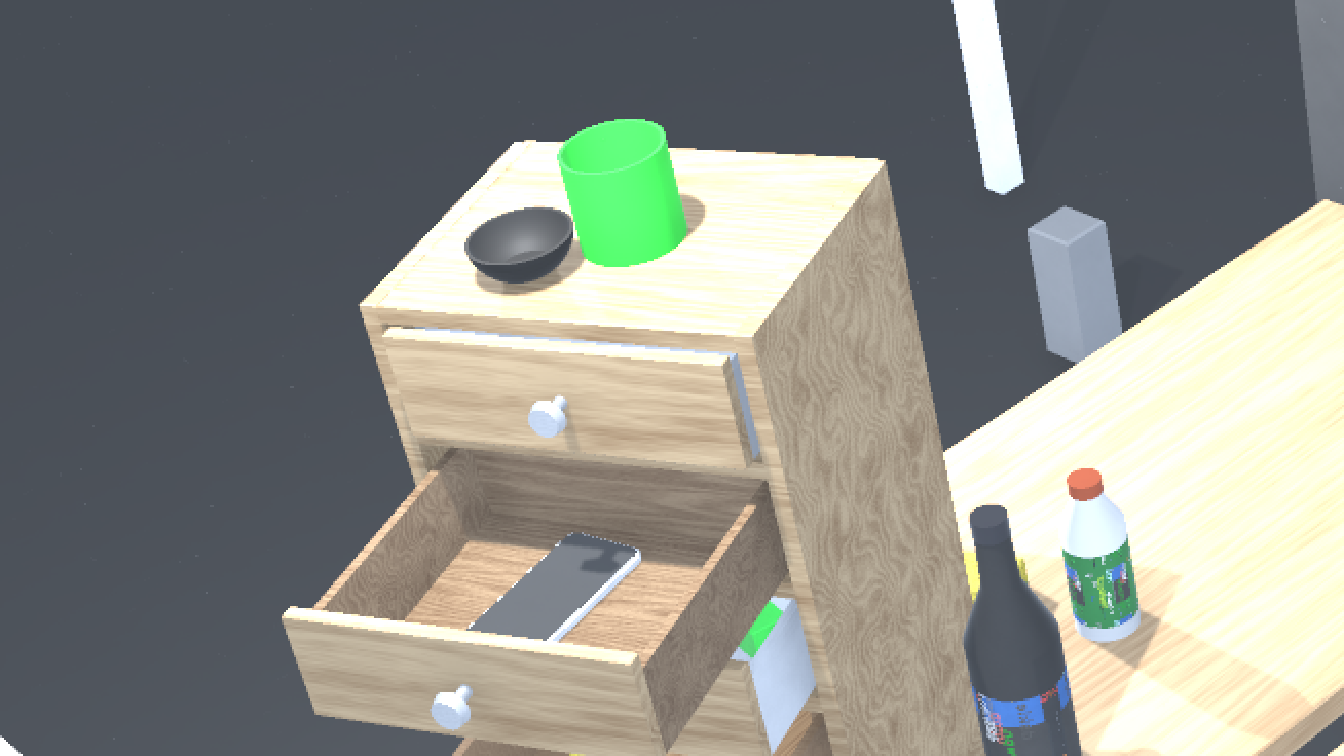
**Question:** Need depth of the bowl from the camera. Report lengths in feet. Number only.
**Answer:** 7.1

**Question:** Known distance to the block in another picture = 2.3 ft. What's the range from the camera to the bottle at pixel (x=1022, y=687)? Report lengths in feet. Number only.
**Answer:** 7.4

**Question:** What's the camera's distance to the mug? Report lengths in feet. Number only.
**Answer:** 6.9

